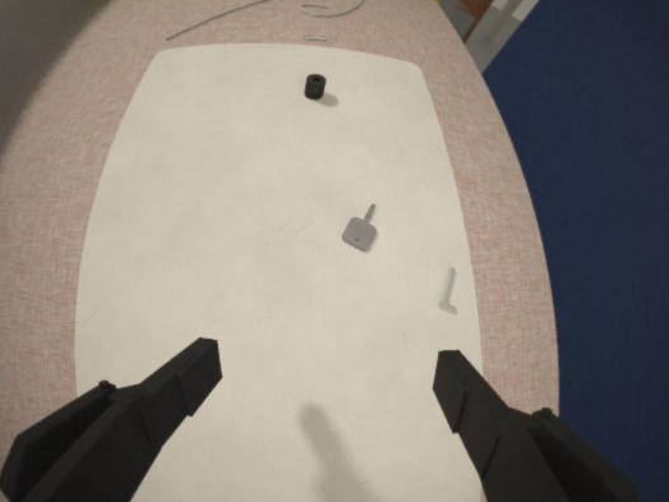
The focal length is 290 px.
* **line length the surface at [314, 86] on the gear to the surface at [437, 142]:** 6 inches
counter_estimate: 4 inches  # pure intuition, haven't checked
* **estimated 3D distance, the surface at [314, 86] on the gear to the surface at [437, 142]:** 6 inches
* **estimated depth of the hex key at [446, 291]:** 10 inches
